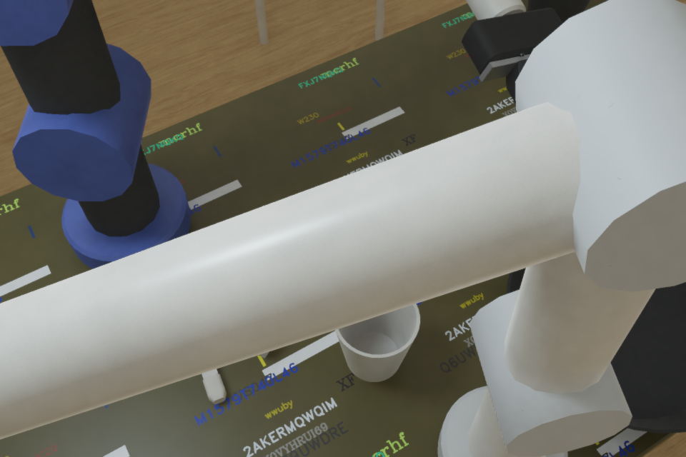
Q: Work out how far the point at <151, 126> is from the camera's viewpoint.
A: 215.1 cm
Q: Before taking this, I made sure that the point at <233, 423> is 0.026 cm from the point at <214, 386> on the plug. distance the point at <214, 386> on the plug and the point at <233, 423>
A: That 0.026 cm doesn't fit this picture. I'd estimate 3.8 cm.
